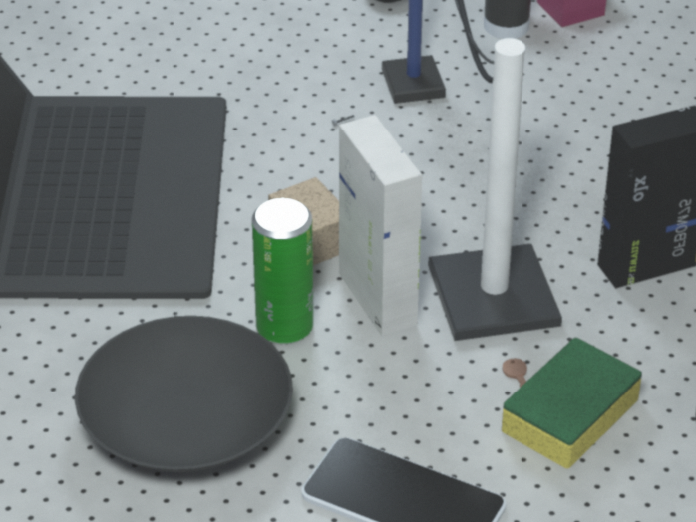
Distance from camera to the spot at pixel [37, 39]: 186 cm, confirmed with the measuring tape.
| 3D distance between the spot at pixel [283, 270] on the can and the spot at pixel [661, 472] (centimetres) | 32 |
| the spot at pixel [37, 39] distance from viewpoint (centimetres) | 186 |
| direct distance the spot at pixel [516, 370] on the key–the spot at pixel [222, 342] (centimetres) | 22 |
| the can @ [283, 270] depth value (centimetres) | 149 |
